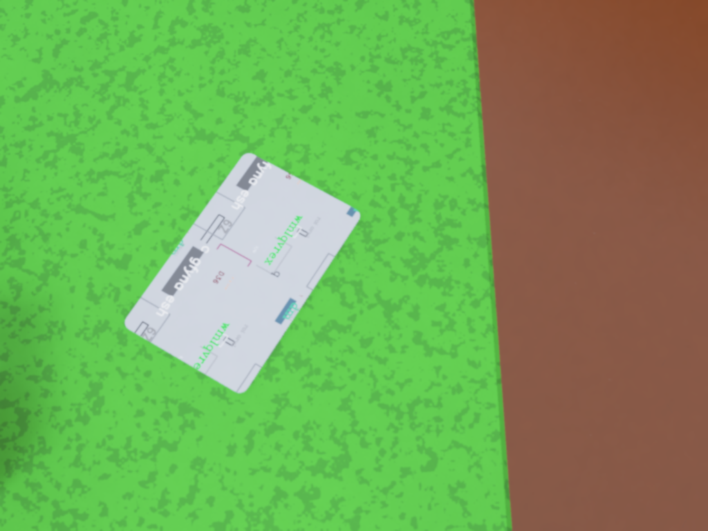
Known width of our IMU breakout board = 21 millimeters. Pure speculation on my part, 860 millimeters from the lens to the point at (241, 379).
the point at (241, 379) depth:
453 millimeters.
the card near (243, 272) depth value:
470 millimeters.
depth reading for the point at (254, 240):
475 millimeters.
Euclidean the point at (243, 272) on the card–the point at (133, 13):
129 millimeters.
